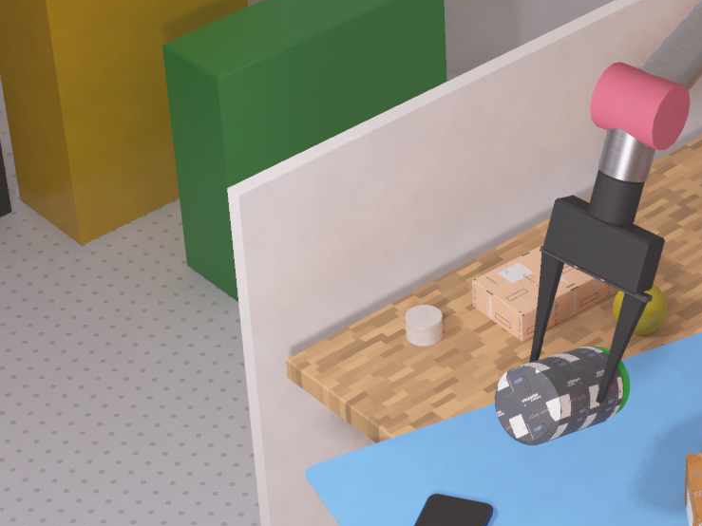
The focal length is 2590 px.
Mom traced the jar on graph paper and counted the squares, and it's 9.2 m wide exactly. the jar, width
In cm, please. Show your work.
9.2 m can't be right, so I'll go by the picture.
Distance ≈ 260.0 cm
Endpoints: (550, 357), (574, 431)
Size in pixels = √((574 − 550)² + (431 − 357)²) = 78 px
True size = distance × size in pixels / focal length = 260.0 × 78 / 2590 = 7.8 cm
